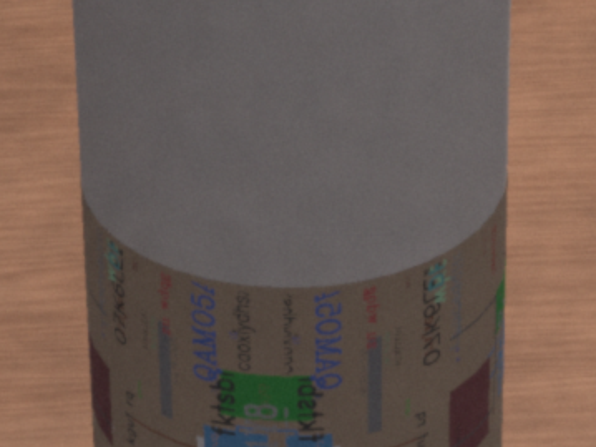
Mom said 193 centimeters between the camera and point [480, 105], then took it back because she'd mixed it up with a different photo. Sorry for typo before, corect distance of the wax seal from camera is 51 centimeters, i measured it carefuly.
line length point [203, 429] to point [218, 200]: 6 centimeters
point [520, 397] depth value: 243 centimeters
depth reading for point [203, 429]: 80 centimeters
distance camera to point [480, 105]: 77 centimeters
